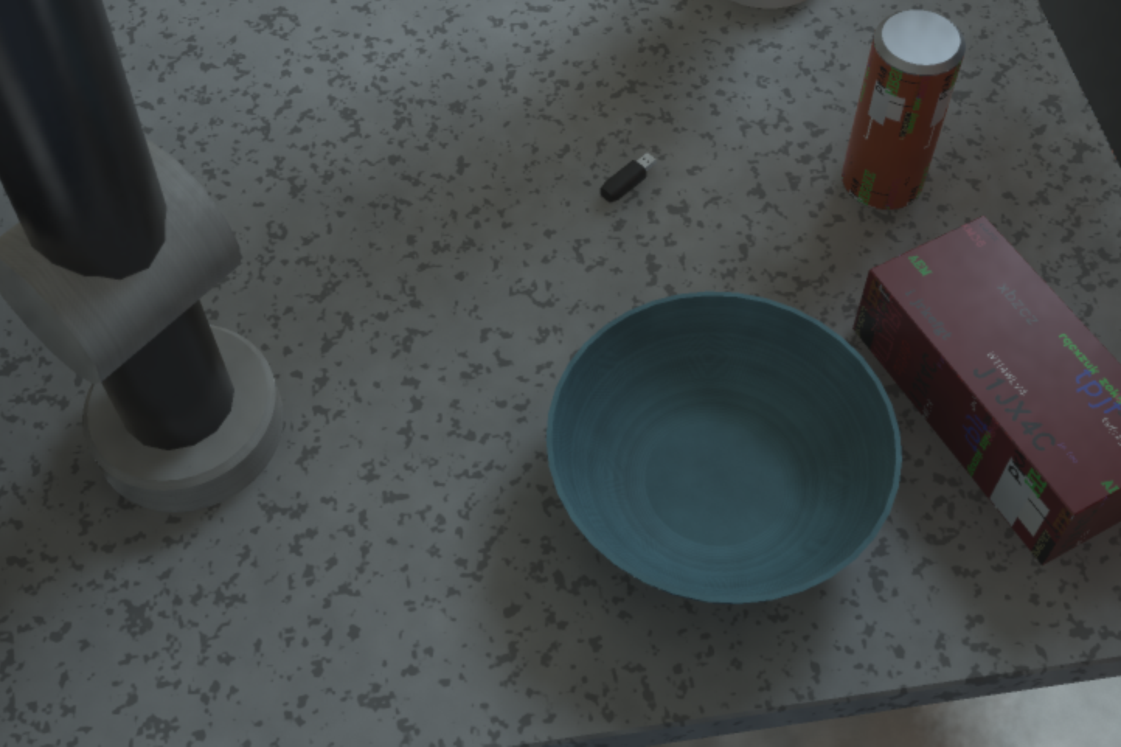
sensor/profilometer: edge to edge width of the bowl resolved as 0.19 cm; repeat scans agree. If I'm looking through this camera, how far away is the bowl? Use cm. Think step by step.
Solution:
0.19 cm can't be right, so I'll go by the picture.
True size ~ 19.0 cm
Endpoints: (547, 448), (899, 448)
Size in the image = 899 - 547 = 352 px
Focal length ~ 1410 px
Distance = focal length * true size / size in the image = 1410 * 19.0 / 352 = 76.1 cm
